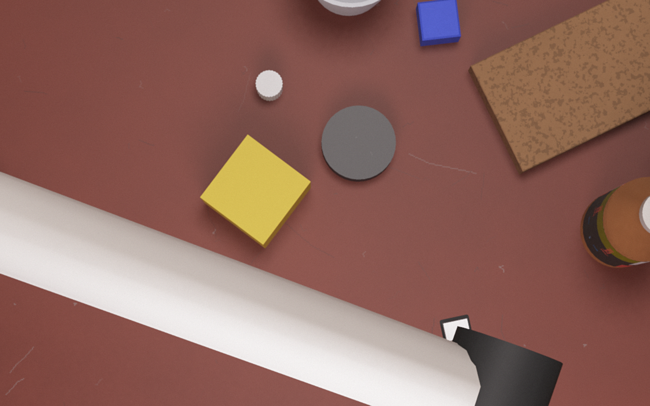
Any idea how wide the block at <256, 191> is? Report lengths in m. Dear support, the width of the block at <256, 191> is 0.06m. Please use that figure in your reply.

0.06m

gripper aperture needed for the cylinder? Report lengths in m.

around 0.06m

